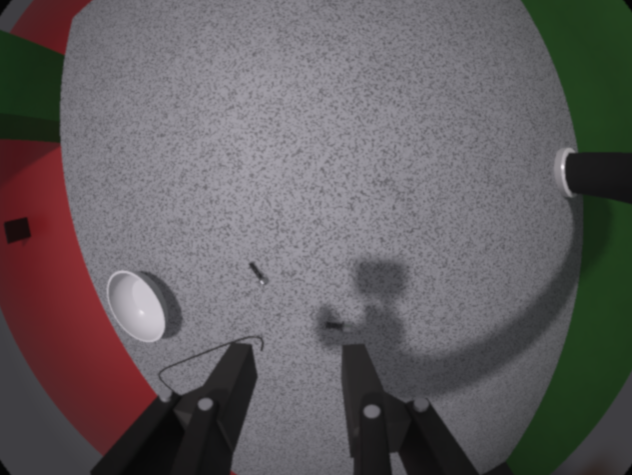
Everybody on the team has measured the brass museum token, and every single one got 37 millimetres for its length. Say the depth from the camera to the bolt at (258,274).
Roughly 273 millimetres

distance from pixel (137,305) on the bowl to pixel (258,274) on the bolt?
Roughly 213 millimetres

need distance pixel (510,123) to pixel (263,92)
Roughly 349 millimetres

